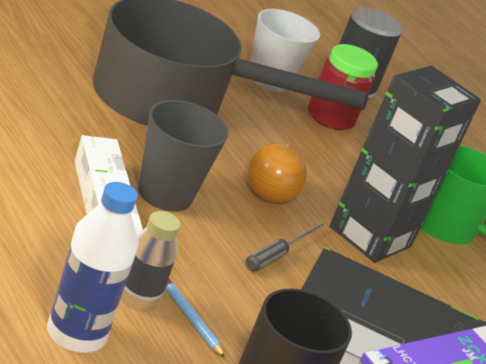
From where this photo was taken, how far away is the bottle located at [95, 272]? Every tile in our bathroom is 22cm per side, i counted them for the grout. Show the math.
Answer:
True size: about 5.7 cm
Opposite edges: (66, 257), (128, 275)
Size in the image = sqrt((128 - 66)^2 + (275 - 257)^2) = 65 px
Focal length: about 1250 px
Distance from the camera = focal length * true size / size in the image = 1250 * 5.7 / 65 = 109.6 cm
